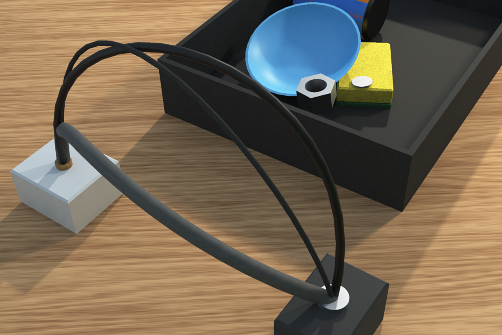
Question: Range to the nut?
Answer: 0.756 m, roughly.

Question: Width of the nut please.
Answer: Around 0.043 m, I'd say.

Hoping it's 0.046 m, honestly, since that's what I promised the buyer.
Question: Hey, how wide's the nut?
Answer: Somewhere near 0.043 m.

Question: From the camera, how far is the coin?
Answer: The coin sits about 0.801 m away.

